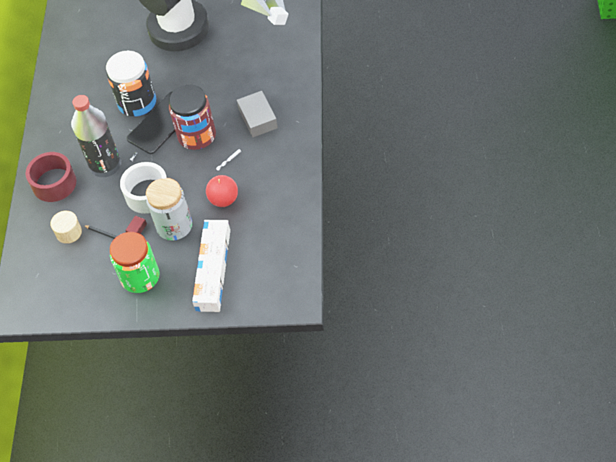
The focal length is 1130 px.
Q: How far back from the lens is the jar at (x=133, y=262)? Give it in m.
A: About 2.08 meters.
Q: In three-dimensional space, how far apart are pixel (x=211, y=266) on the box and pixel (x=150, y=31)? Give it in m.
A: About 0.63 meters.
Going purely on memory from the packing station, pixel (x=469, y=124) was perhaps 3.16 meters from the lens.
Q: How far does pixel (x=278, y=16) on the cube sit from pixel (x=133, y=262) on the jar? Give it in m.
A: About 0.56 meters.
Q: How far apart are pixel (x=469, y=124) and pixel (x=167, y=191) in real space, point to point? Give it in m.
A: About 1.34 meters.
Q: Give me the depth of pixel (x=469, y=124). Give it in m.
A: About 3.24 meters.
